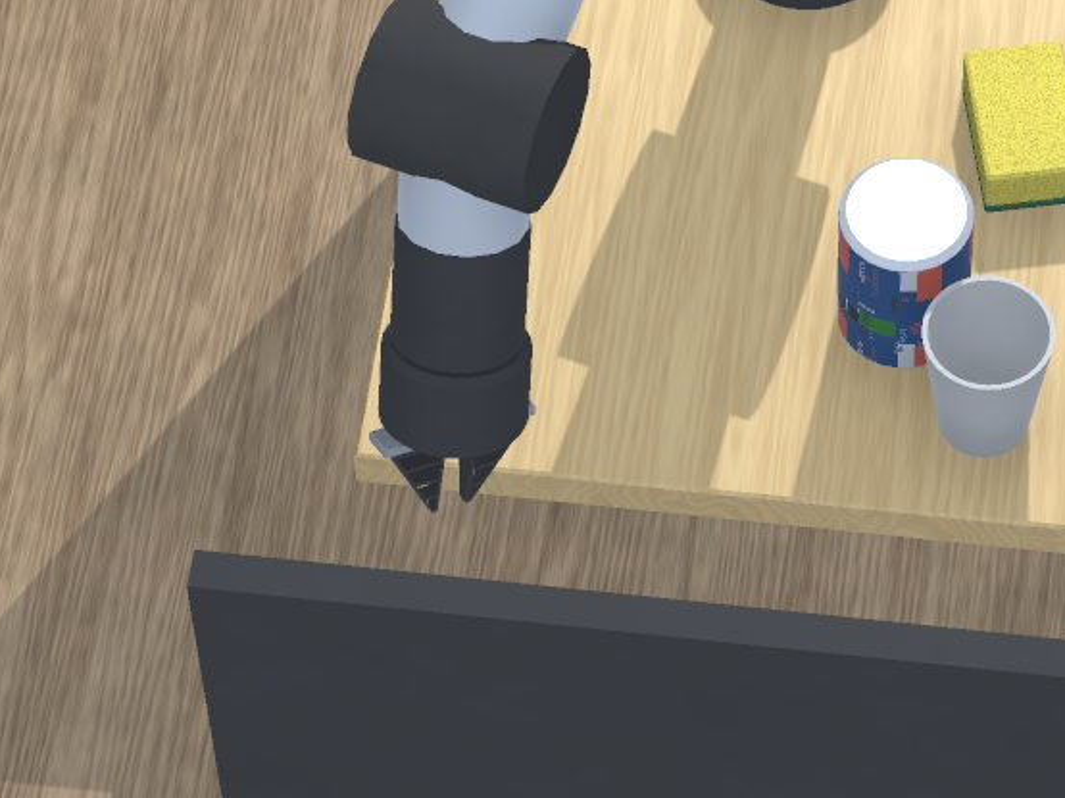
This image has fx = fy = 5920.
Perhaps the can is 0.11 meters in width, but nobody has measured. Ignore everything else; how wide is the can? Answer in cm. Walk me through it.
Distance ≈ 322.9 cm
Endpoints: (839, 261), (972, 265)
Size in the image = √((972 − 839)² + (265 − 261)²) = 133 px
Actual size = distance × size in the image ÷ focal length = 322.9 × 133 ÷ 5920 = 7.3 cm
